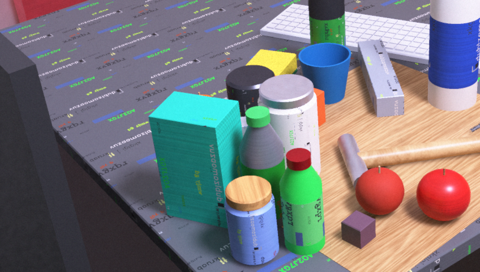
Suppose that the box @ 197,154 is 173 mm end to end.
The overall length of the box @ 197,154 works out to 173 mm.
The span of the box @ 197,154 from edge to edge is 110 mm.
